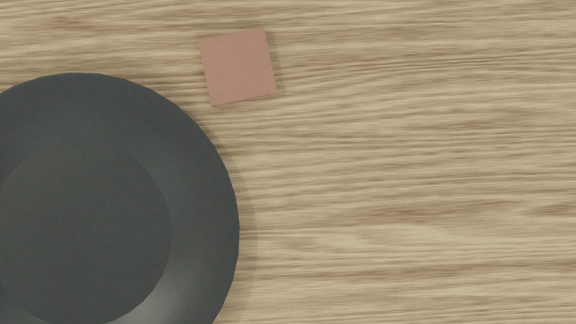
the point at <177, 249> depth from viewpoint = 1.34 meters.
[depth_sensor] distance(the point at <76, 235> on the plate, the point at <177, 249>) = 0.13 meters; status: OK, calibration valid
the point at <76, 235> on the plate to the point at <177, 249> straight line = 0.13 meters.
